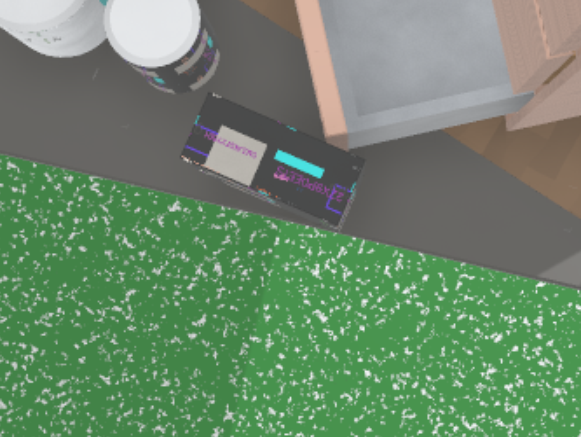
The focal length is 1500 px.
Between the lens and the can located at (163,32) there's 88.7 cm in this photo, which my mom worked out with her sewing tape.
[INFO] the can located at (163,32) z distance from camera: 88.7 cm
